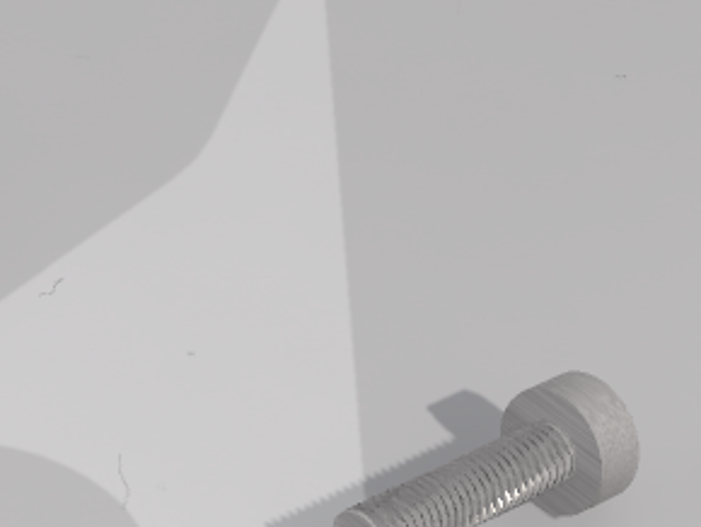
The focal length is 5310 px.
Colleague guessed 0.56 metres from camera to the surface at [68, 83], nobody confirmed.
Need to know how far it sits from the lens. 0.65 metres.
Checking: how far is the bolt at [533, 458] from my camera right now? 0.59 metres.
